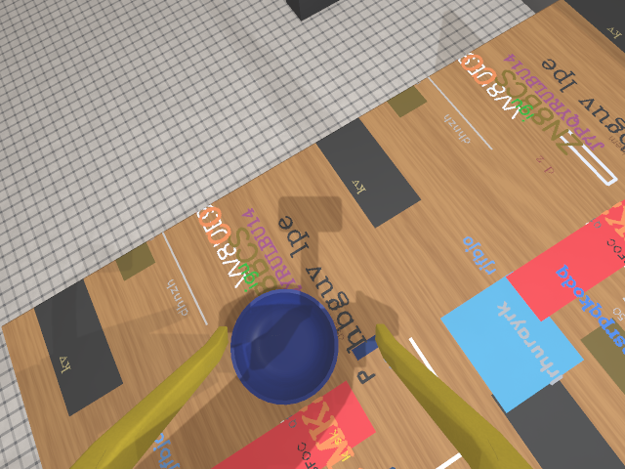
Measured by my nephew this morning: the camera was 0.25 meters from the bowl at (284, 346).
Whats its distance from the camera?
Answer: The depth is 0.25 meters.
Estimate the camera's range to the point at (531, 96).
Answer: That's 0.293 meters.
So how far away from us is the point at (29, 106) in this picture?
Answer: 1.389 meters.
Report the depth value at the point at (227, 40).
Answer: The camera is 1.397 meters from the point at (227, 40).
